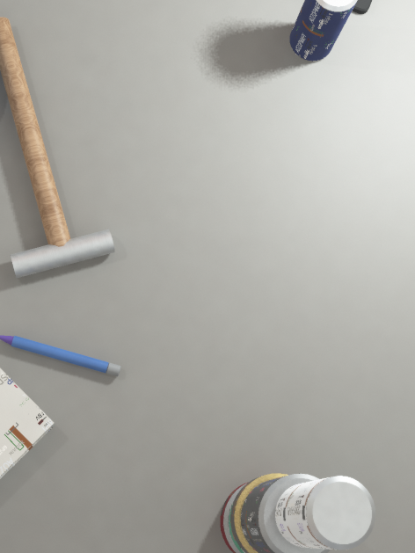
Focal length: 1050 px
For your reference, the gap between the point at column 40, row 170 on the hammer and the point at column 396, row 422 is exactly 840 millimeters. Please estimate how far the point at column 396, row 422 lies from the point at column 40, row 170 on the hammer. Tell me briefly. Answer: Using the given value, 840 millimeters.
